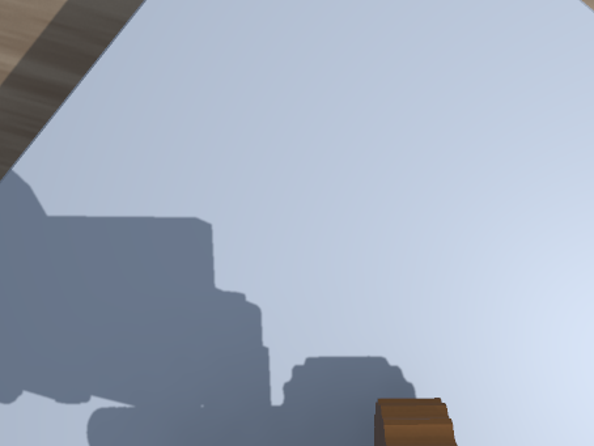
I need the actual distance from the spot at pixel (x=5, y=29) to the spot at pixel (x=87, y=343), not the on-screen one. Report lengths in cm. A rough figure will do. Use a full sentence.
Measured point to point, the spot at pixel (x=5, y=29) and the spot at pixel (x=87, y=343) are 11 centimetres apart.
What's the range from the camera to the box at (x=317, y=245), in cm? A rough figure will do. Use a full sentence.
Along the camera's viewing axis, the box at (x=317, y=245) is 16 centimetres out.
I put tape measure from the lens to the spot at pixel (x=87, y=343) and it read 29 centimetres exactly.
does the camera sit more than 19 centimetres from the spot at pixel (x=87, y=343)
Yes
